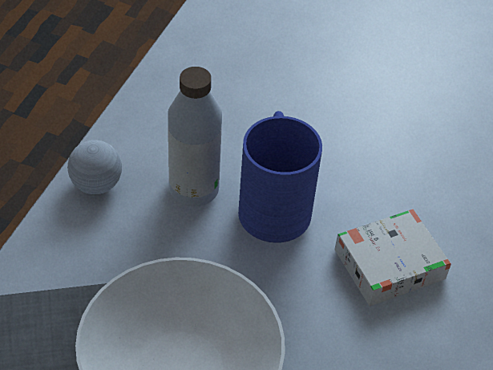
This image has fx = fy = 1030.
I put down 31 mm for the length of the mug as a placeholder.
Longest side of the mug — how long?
about 128 mm

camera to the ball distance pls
about 1047 mm

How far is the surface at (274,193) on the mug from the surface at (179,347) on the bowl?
about 174 mm

